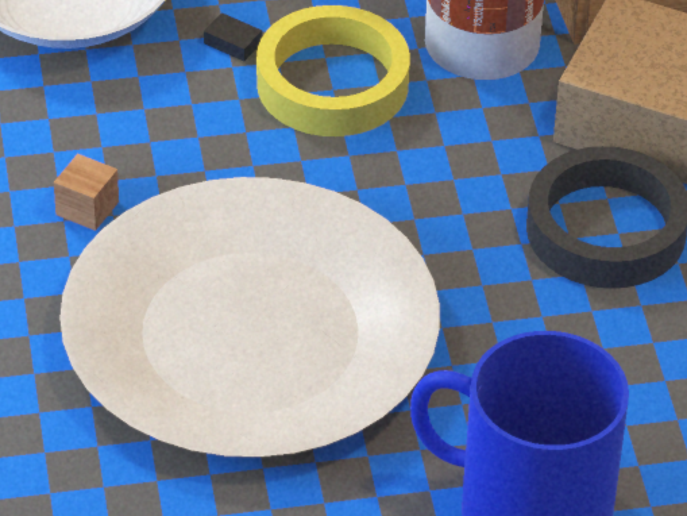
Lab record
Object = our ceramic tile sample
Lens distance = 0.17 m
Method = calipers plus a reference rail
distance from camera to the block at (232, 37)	2.02 m
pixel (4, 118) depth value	1.98 m
